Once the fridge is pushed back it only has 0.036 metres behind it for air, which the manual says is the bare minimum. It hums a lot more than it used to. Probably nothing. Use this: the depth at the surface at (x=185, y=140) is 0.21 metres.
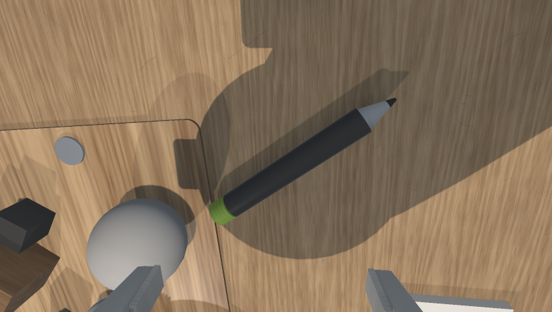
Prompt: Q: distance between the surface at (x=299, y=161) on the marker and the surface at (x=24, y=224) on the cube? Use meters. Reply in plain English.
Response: 0.228 metres

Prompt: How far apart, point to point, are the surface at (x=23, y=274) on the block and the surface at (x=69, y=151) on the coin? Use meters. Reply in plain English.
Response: I get 0.116 metres.

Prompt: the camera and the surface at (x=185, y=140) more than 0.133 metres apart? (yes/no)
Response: yes

